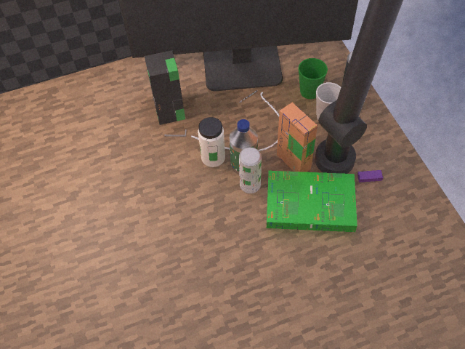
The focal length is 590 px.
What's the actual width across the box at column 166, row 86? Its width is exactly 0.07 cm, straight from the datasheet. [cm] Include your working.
0.07 cm can't be right, so I'll go by the picture.
Distance ≈ 149.1 cm
Opposite edges: (152, 90), (180, 84)
Span in the image = √((180 - 152)² + (90 - 84)²) = 29 px
Physical span = distance × span in the image / focal length = 149.1 × 29 / 590 = 7.3 cm
